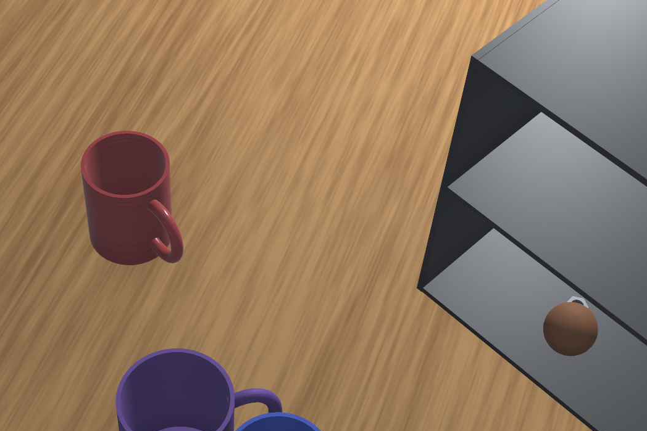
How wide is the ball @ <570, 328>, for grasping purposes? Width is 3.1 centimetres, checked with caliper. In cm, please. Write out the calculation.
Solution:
Physical span = 3.1 cm, as given
So the width is 3.1 cm.
